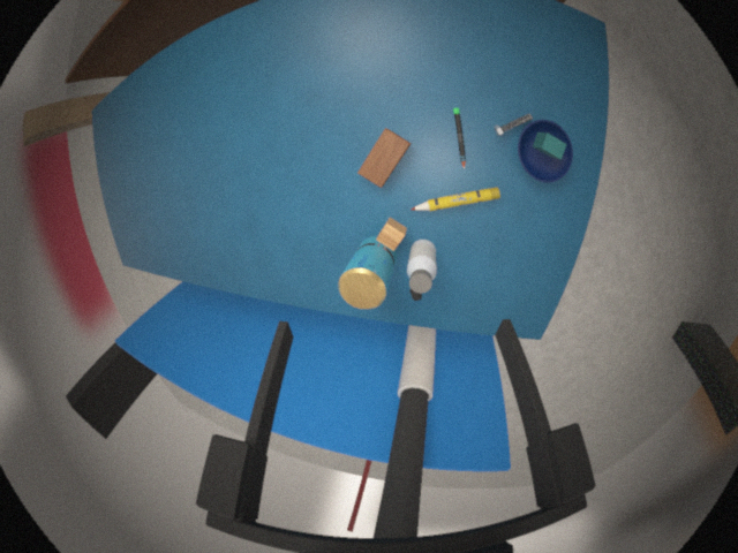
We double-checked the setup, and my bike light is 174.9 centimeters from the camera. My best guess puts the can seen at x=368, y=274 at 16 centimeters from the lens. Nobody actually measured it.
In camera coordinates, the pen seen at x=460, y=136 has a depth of 31 centimeters.
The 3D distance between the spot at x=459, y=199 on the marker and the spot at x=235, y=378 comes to 72.7 centimeters.
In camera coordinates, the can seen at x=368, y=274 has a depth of 32.6 centimeters.
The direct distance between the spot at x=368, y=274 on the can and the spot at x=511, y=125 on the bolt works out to 29.4 centimeters.
